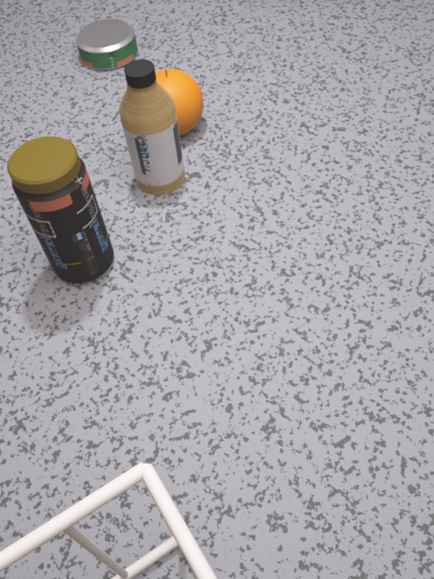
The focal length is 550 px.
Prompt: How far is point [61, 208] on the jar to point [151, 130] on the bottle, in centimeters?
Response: 14.2 centimeters

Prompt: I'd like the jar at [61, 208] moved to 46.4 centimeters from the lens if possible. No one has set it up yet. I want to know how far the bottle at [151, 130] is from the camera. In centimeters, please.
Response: 55.7 centimeters

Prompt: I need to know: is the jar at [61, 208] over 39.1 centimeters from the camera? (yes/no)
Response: yes

